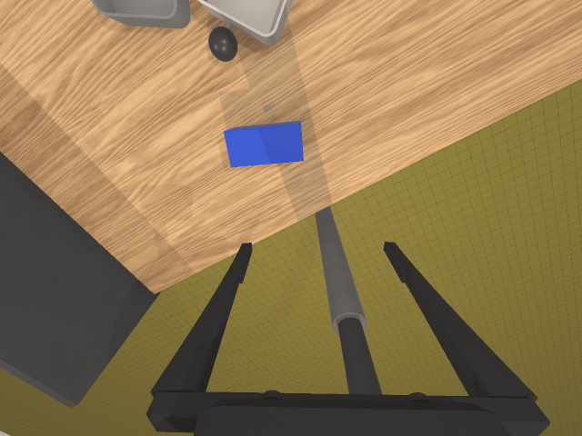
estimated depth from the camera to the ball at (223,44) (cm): 33
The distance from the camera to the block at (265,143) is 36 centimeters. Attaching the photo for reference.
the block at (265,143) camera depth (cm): 36
